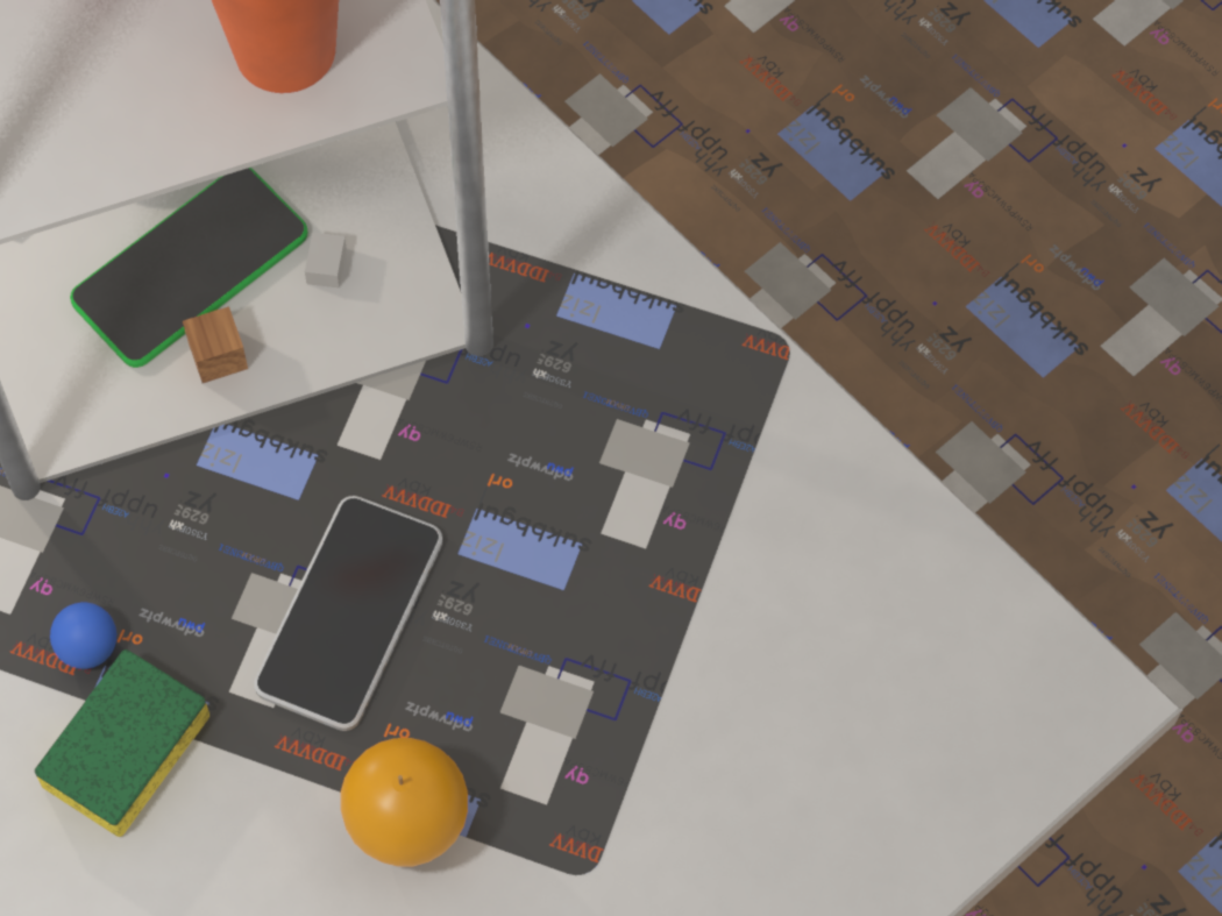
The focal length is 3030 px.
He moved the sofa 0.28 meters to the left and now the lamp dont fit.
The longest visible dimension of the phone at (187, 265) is 0.15 meters.
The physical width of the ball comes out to 0.04 meters.
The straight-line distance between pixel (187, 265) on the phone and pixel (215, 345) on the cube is 0.08 meters.
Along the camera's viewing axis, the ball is 1.81 meters out.
